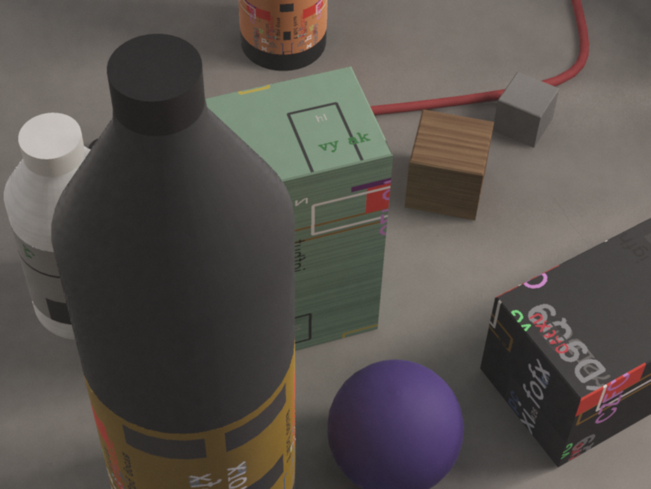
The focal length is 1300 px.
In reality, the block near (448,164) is 4.3 centimeters wide.
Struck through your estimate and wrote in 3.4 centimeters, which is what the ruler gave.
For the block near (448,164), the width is 3.4 centimeters.
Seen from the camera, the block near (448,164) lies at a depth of 58.5 centimeters.
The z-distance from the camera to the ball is 48.4 centimeters.
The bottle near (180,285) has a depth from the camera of 34.7 centimeters.
